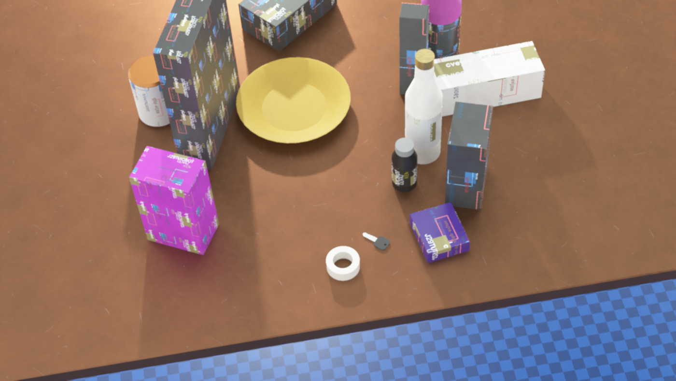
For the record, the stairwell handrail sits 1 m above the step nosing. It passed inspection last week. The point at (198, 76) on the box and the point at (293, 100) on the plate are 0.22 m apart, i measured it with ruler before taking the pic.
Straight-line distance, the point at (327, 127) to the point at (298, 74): 0.12 m.
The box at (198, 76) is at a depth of 1.46 m.
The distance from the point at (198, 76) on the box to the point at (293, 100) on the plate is 0.22 m.
